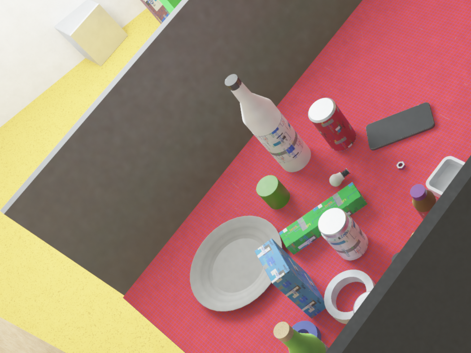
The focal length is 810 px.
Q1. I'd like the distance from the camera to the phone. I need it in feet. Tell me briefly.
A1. Depth: 5.9 feet.

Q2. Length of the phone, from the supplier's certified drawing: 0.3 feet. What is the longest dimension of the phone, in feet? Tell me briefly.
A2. It's 0.3 feet long.

